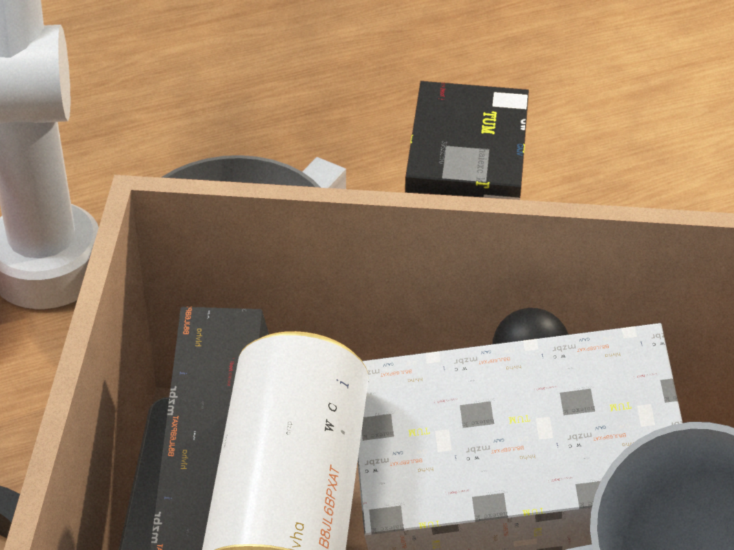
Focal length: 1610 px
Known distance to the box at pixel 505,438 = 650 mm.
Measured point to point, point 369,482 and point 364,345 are 148 mm apart.
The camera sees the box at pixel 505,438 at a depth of 650 mm.
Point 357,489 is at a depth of 776 mm.
